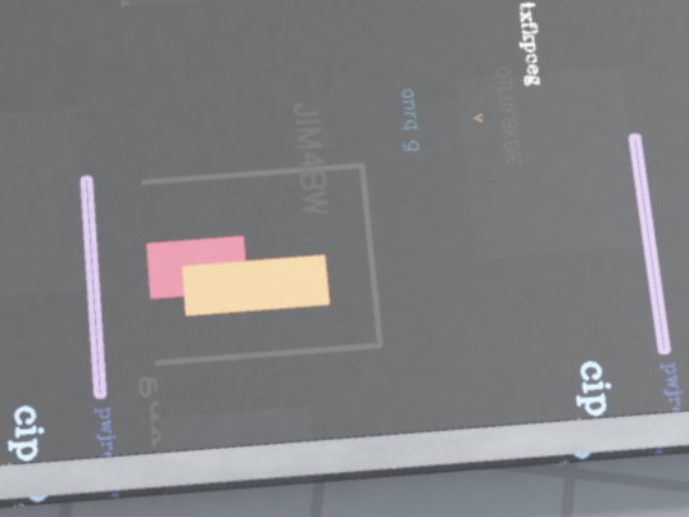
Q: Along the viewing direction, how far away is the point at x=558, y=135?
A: 23.4 inches
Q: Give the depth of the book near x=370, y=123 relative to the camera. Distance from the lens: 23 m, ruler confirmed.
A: It looks closer to 23.4 inches, so I'd double-check that 23 m.
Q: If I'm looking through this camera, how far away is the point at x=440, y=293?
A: 22.8 inches
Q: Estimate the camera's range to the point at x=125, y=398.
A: 22.5 inches
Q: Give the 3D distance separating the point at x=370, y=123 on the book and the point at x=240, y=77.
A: 1.1 inches
